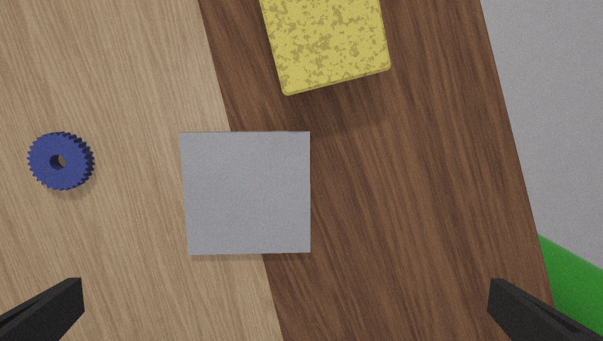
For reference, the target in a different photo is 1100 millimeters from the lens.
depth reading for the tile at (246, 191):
277 millimeters
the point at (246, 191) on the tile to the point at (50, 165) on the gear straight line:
145 millimeters
